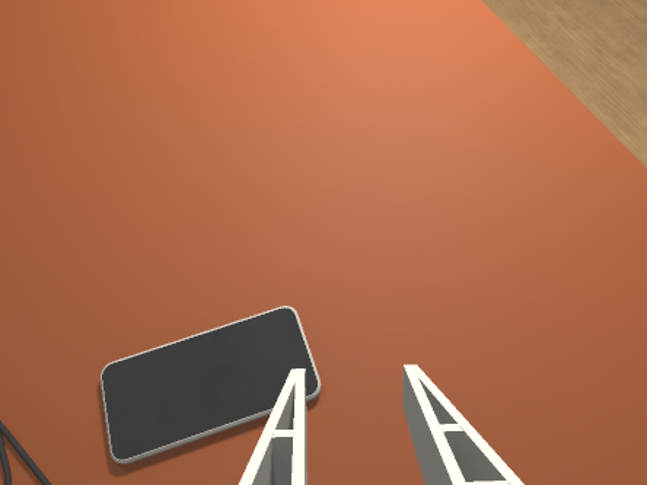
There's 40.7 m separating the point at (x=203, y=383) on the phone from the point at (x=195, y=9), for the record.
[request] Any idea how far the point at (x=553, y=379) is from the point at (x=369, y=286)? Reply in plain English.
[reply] They're about 14.2 cm apart.
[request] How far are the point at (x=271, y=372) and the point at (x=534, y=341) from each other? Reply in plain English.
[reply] Straight line: 18.7 cm.
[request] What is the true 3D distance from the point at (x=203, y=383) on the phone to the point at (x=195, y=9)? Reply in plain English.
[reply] It looks closer to 40.7 cm, so I'd double-check that 40.7 m.
